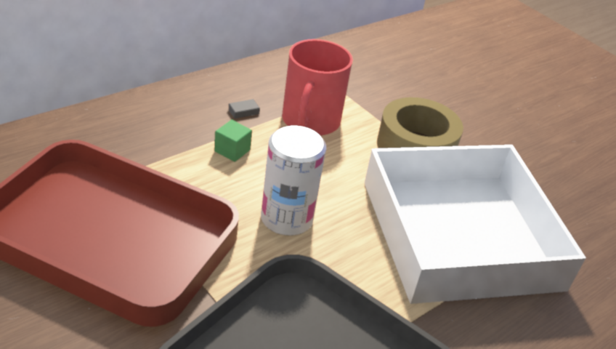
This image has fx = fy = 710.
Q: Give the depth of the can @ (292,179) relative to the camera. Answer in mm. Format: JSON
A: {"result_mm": 804}
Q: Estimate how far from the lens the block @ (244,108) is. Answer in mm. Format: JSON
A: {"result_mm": 1039}
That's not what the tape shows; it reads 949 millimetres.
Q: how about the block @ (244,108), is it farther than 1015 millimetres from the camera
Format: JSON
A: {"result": false}
